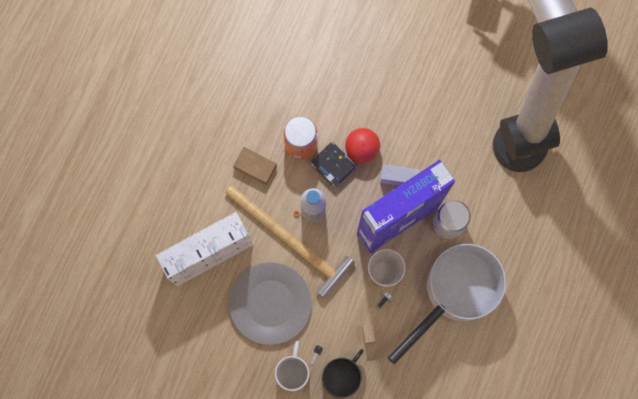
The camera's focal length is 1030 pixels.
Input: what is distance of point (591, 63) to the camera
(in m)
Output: ~2.51 metres
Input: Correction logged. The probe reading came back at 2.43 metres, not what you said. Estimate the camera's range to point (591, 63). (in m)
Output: 2.43 metres
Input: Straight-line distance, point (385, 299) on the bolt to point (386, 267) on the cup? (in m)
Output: ~0.07 metres
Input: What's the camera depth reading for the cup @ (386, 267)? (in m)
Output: ~2.33 metres
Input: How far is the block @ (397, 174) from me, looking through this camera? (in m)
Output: ~2.34 metres
